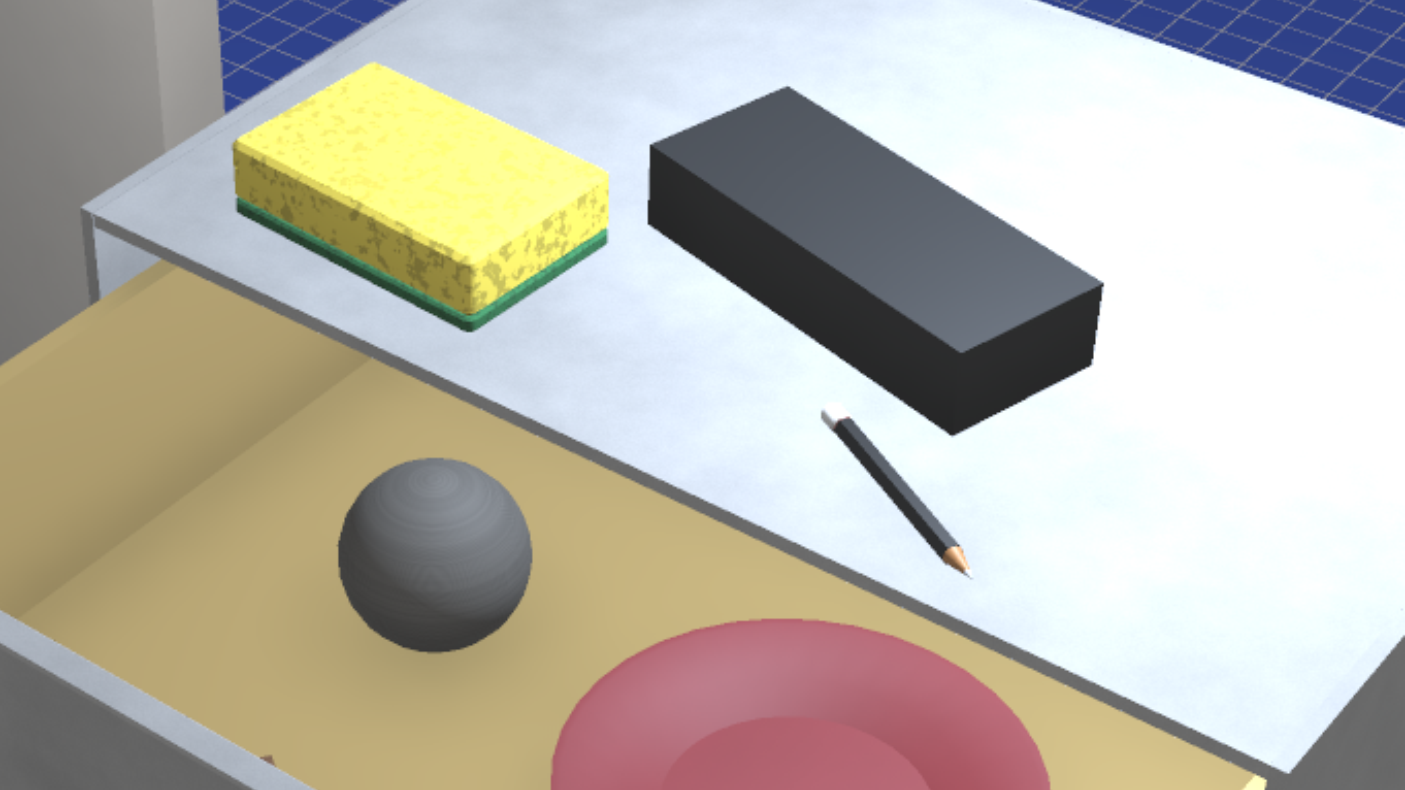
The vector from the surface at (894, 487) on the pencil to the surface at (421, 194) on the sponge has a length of 191 mm.
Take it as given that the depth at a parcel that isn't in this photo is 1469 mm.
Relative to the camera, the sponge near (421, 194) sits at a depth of 1017 mm.
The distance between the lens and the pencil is 929 mm.
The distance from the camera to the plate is 1017 mm.
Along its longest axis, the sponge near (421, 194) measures 114 mm.
